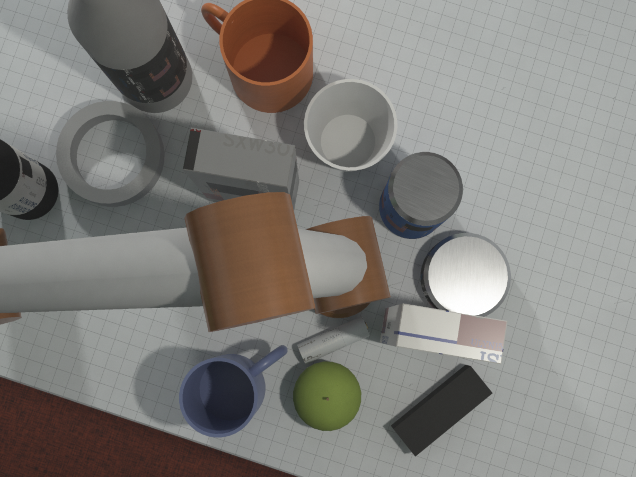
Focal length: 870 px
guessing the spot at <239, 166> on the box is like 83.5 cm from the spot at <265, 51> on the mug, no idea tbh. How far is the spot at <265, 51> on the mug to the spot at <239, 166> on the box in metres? Around 0.231 m, point to point.
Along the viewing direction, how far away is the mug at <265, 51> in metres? It's about 0.895 m away.
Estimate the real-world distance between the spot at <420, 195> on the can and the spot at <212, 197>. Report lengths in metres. About 0.213 m, straight-line.
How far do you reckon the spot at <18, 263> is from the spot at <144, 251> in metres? They're about 0.111 m apart.
